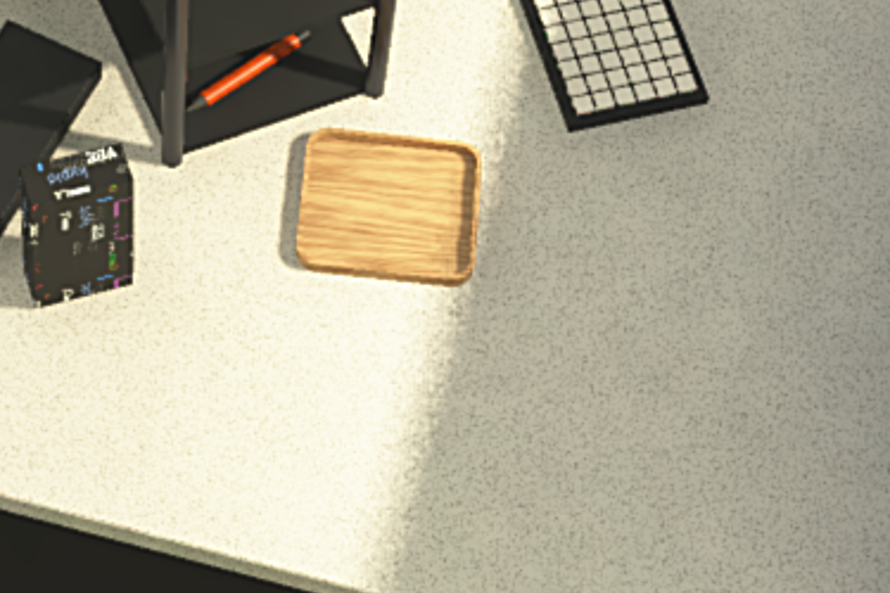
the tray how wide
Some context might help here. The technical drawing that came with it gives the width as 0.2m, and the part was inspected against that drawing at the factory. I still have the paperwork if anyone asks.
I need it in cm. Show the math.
Actual size = 20.0 cm (given)
Answer: 20.0 cm
